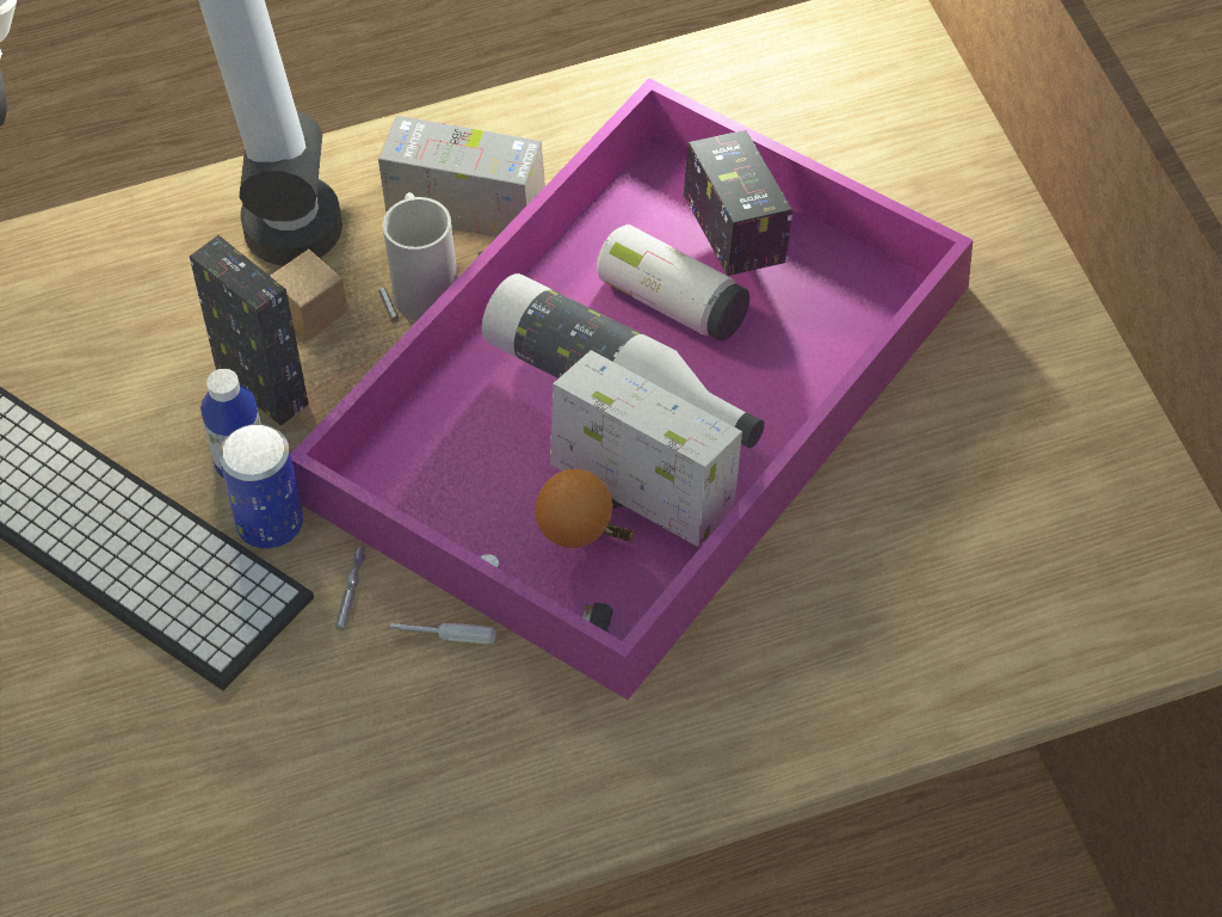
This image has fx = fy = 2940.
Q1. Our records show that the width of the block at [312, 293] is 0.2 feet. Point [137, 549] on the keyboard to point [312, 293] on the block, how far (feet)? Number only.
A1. 1.1

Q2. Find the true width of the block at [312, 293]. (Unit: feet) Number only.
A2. 0.2

